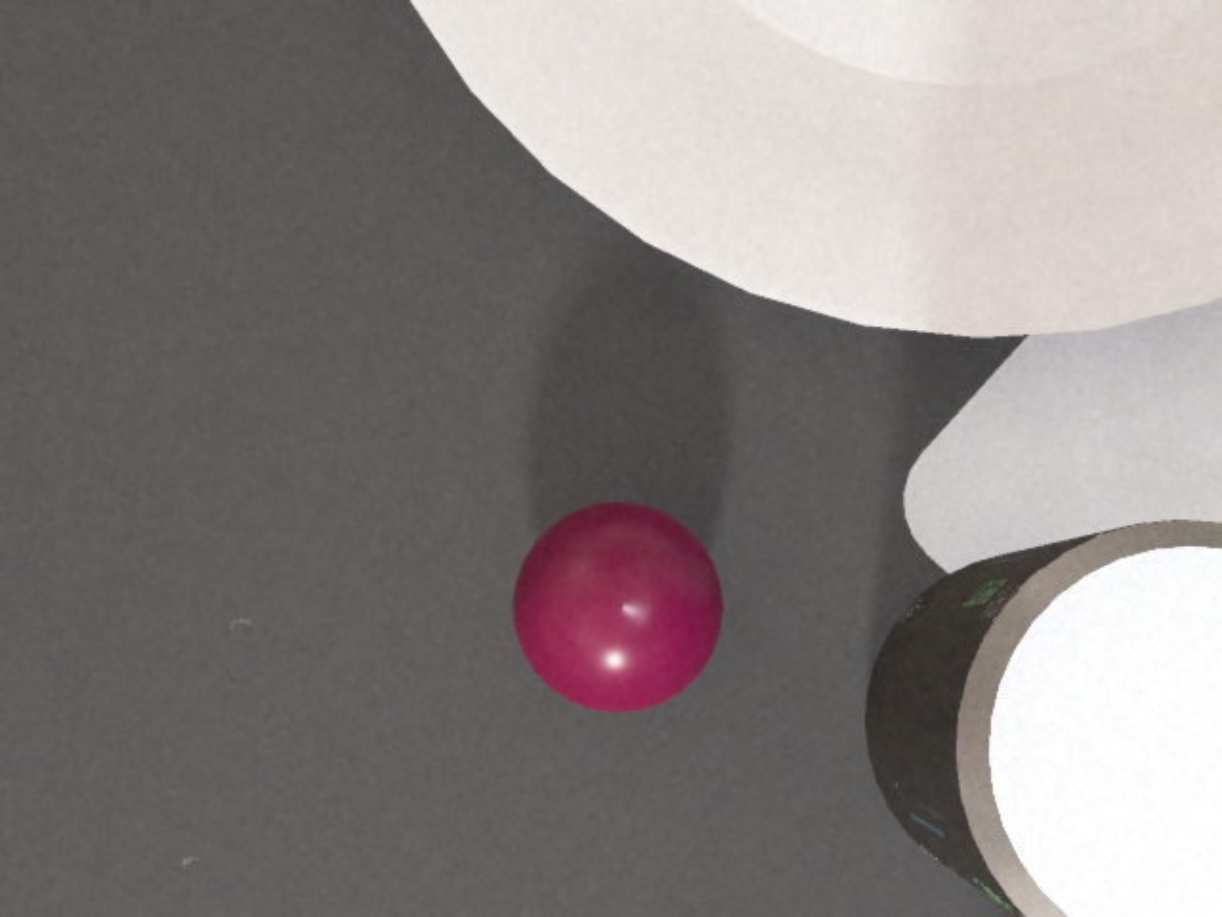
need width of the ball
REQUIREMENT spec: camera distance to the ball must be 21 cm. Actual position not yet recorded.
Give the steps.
Distance ≈ 39.4 cm
Opposite edges: (512, 607), (722, 607)
Apparent size = 722 - 512 = 210 px
Focal length ≈ 2120 px
True size = distance * apparent size / focal length = 39.4 * 210 / 2120 = 3.9 cm
